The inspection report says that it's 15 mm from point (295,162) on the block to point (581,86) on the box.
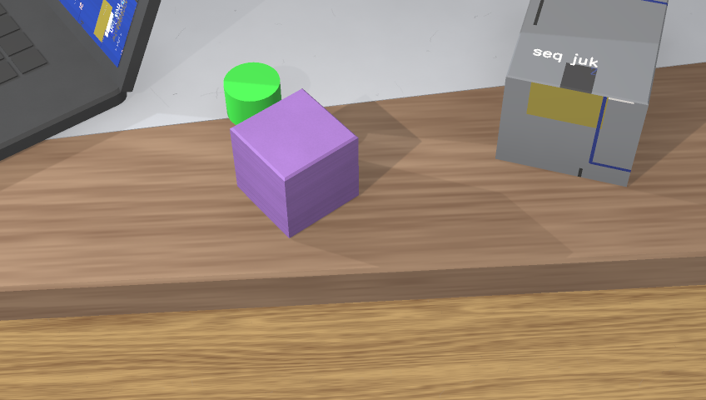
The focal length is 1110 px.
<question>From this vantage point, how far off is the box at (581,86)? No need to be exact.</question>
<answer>around 57 cm</answer>
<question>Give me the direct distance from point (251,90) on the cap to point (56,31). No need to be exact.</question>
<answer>around 14 cm</answer>
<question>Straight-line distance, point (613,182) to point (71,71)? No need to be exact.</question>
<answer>around 32 cm</answer>
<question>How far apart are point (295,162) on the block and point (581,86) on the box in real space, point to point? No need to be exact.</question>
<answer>I think there's been a mix-up: it looks like 15 cm, not 15 mm.</answer>
